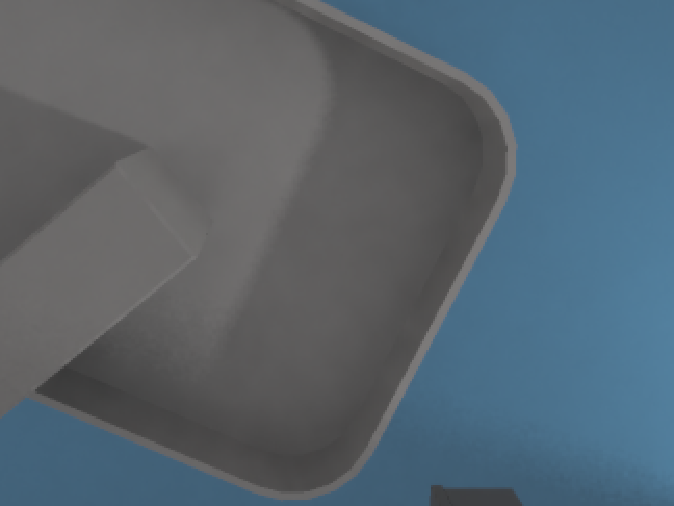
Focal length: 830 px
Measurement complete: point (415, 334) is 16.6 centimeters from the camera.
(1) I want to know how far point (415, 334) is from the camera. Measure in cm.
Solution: That's given as 16.6 centimeters.
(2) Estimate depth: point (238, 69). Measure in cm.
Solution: 16.4 centimeters from the camera.
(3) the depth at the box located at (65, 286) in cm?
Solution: That's 13 centimeters.
